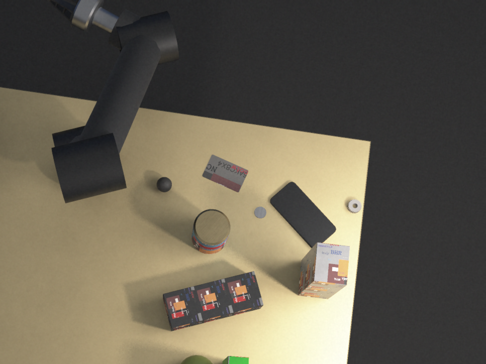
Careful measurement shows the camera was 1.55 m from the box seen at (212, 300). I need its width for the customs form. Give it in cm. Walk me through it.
Depth = 155.0 cm (given)
Endpoints: (208, 282), (217, 318)
Apparent size = √((217 - 208)² + (318 - 282)²) = 37 px
Focal length ≈ 950 px
True size = depth × apparent size / focal length = 155.0 × 37 / 950 = 6.0 cm
